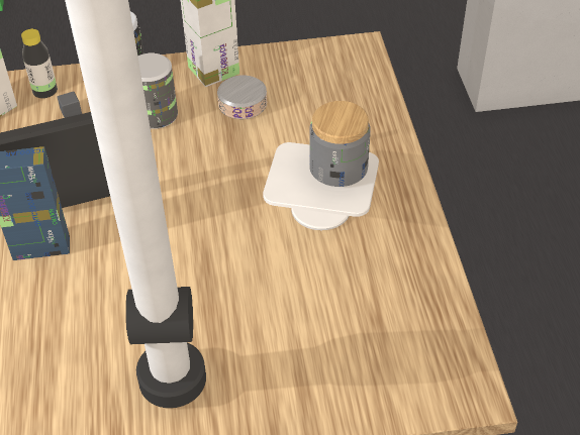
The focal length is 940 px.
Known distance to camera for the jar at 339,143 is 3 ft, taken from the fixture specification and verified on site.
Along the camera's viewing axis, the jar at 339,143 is 3 ft out.
